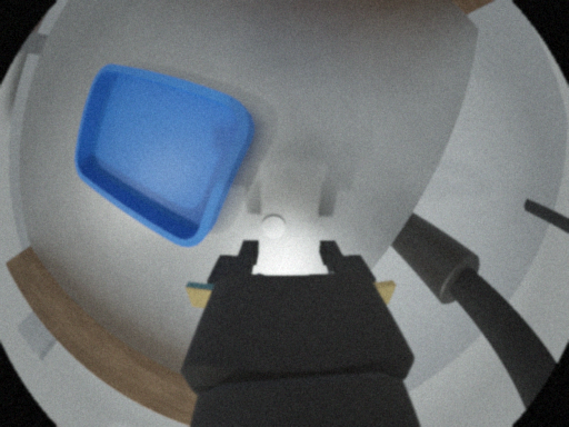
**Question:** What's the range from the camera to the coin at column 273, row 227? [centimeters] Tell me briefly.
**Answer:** Roughly 17.3cm.

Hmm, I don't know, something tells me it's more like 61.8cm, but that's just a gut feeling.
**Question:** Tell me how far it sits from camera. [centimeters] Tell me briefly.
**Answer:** The depth is 17.3cm.

